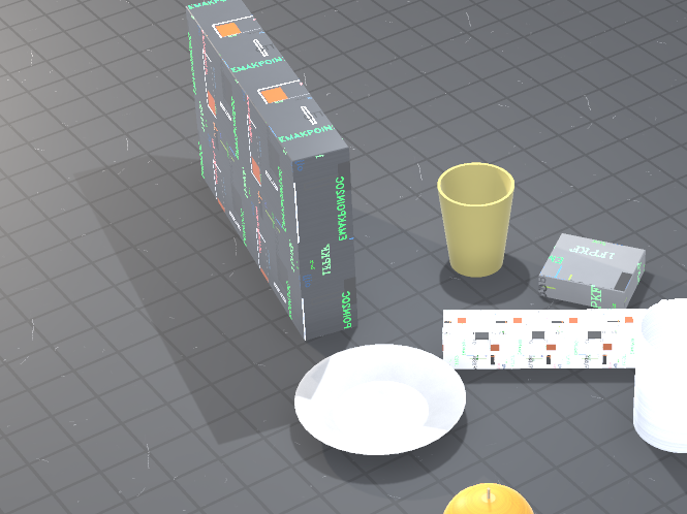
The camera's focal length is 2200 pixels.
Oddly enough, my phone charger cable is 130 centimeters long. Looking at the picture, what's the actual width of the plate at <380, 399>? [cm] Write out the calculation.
Distance from the camera ≈ 201.4 cm
Endpoints: (294, 399), (465, 399)
Size in the image = 465 - 294 = 171 px
Actual size = distance from the camera * size in the image / focal length = 201.4 * 171 / 2200 = 15.7 cm
